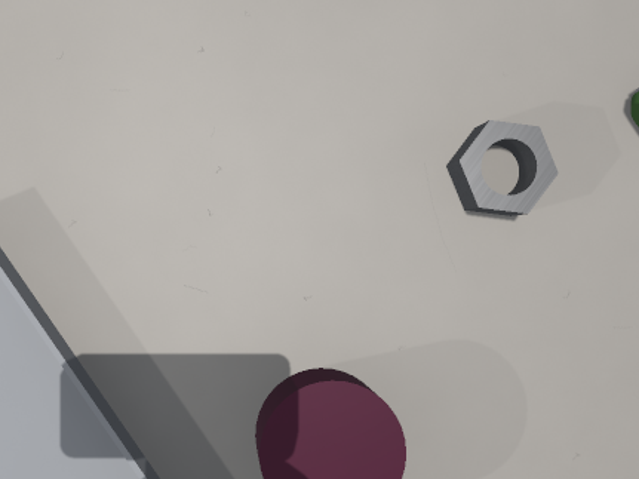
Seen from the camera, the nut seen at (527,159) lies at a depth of 30.1 cm.
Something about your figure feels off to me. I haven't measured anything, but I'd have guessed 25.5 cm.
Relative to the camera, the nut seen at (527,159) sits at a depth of 30.1 cm.
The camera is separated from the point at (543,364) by 31 cm.
